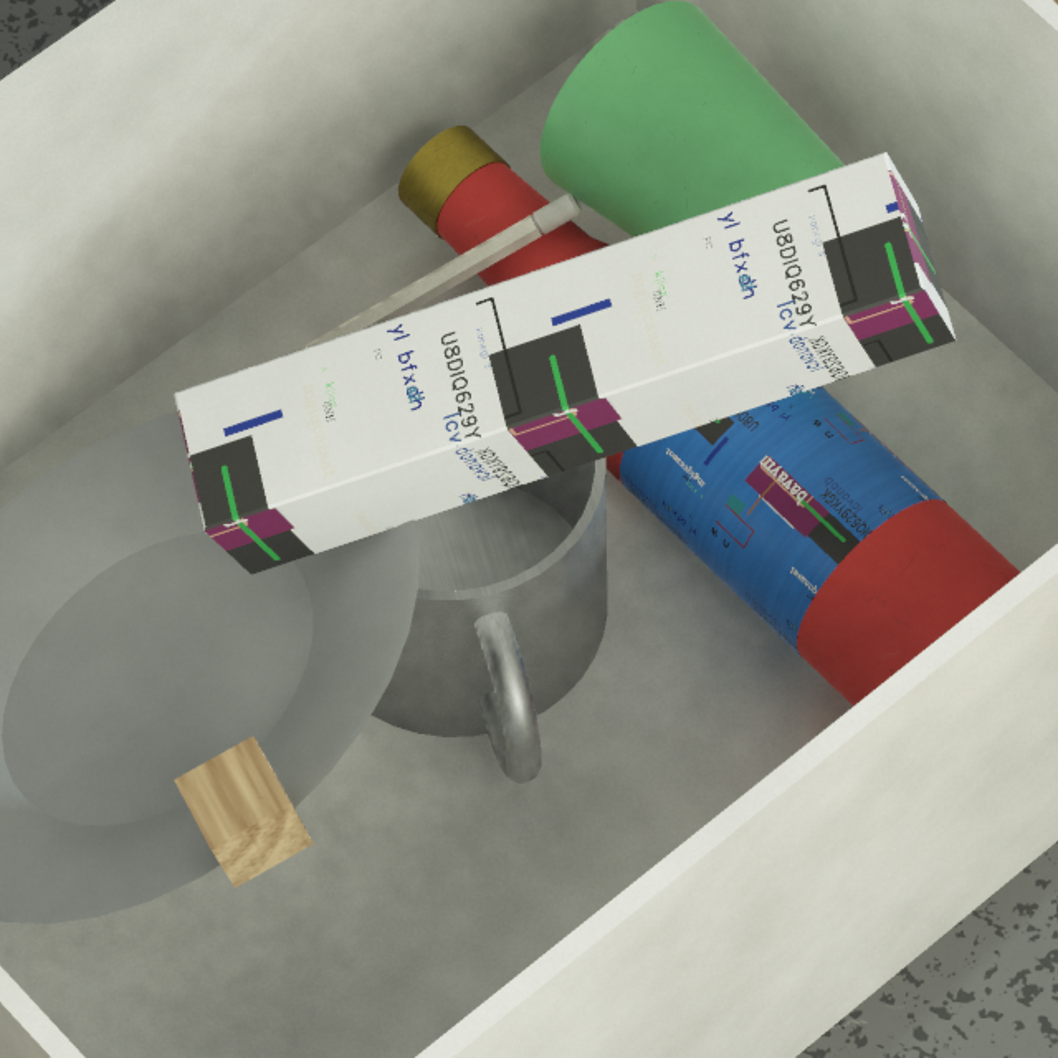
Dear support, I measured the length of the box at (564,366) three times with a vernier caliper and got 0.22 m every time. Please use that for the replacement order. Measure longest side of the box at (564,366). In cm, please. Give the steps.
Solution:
True span ≈ 22.0 cm (from the question)
Answer: 22.0 cm
